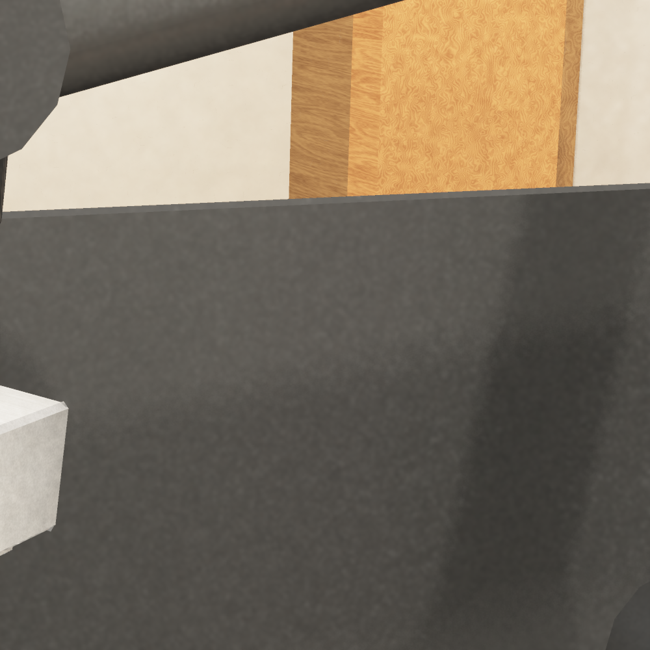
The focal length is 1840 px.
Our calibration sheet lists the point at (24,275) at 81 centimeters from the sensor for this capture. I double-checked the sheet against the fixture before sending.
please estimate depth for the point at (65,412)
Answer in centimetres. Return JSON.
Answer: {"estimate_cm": 64.5}
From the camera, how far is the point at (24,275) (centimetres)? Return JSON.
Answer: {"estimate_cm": 81}
